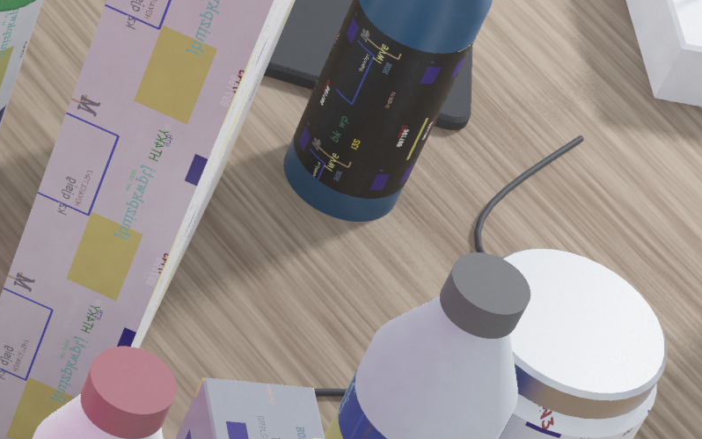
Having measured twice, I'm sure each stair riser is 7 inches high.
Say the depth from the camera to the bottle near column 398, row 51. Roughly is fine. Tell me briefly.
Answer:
It's about 45 inches away.
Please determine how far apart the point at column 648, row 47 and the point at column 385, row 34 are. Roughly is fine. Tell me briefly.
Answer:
Estimated: 10 inches.
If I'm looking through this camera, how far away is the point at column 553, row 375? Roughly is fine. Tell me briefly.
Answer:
The depth is 41 inches.
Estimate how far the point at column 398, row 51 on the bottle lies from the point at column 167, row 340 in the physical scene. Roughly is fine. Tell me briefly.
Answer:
Estimated: 6 inches.
